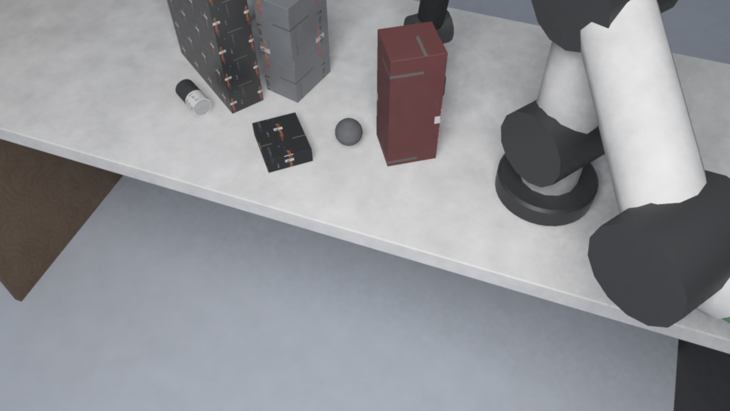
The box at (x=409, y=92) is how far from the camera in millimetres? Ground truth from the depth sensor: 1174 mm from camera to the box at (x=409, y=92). 1174 mm.
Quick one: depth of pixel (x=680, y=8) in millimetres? Around 3247 mm.
